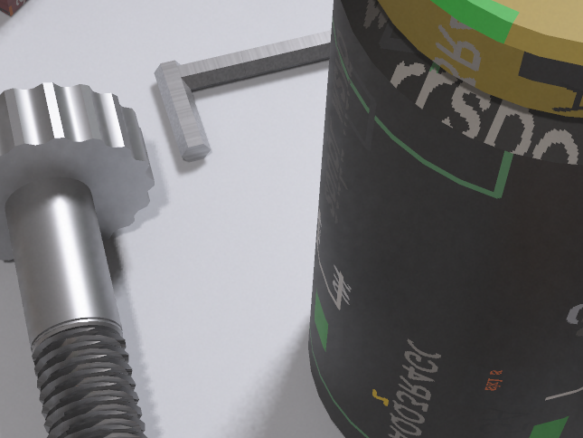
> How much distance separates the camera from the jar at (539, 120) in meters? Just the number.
0.19
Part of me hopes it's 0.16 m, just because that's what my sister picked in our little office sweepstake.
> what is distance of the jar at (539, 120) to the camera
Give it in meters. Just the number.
0.19
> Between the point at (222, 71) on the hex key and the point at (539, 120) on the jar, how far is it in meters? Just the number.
0.18
